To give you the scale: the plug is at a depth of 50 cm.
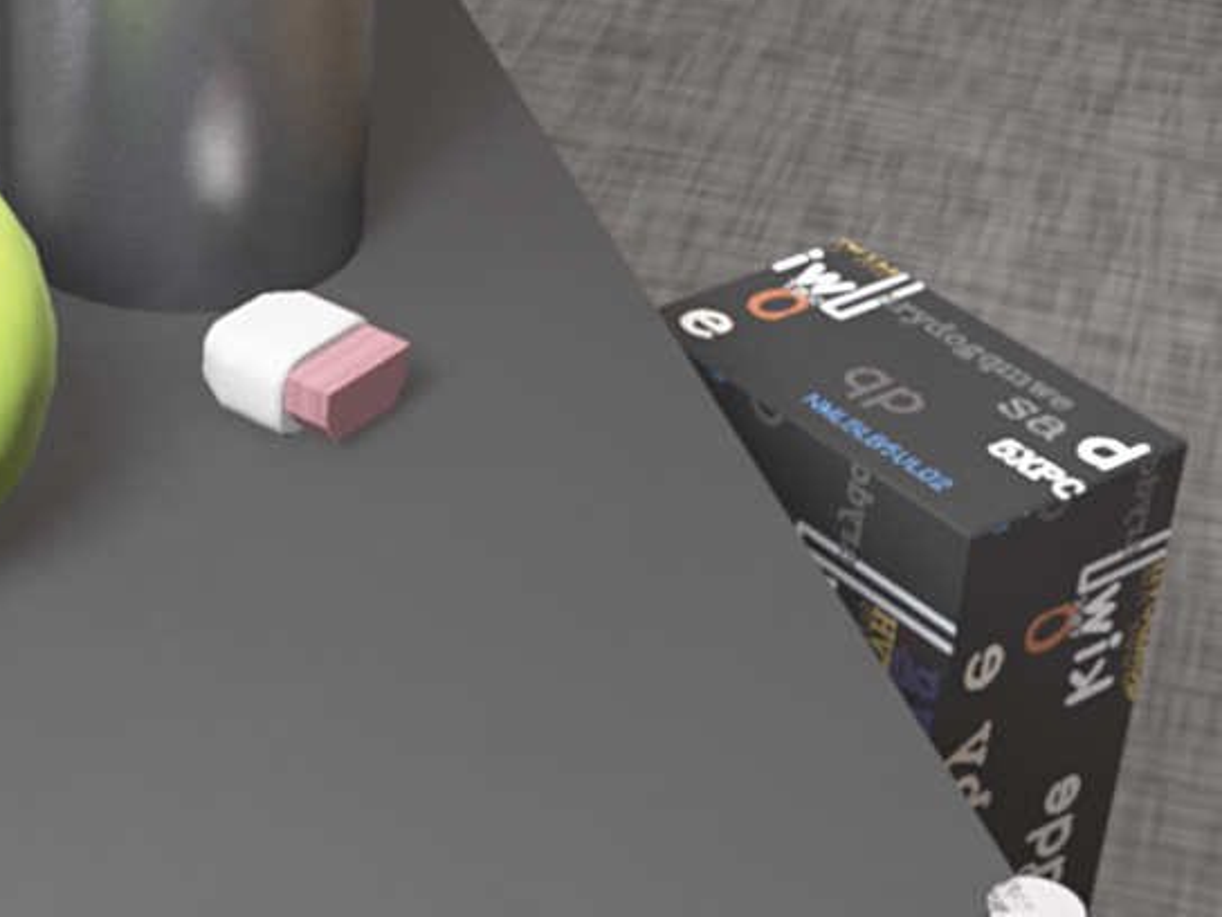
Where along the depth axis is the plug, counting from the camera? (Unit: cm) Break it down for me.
Distance from the camera ≈ 50.0 cm, as given
There's nothing to calculate: the depth is 50.0 cm.
